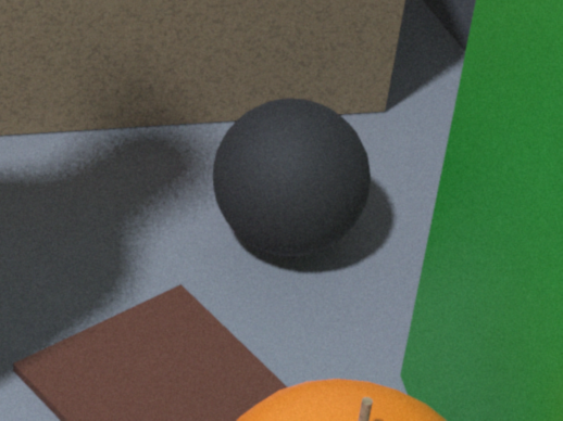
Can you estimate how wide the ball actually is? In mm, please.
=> 42
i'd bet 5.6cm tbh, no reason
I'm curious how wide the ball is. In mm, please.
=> 42
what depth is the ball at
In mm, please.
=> 830
